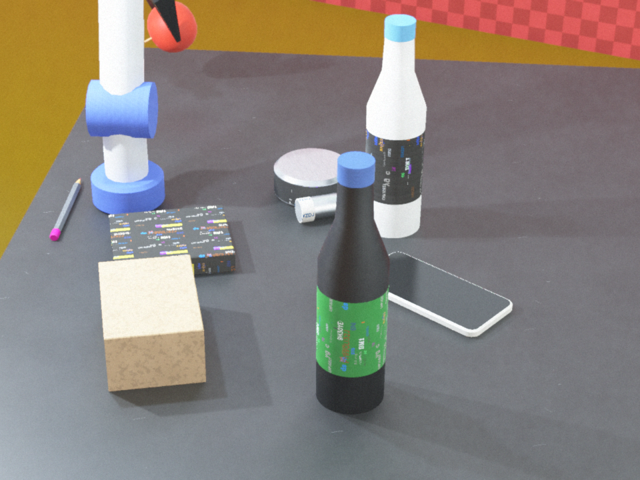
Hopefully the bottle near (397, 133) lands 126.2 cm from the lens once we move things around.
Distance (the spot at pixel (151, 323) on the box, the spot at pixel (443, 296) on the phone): 29.8 cm.
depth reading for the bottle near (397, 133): 134.6 cm.
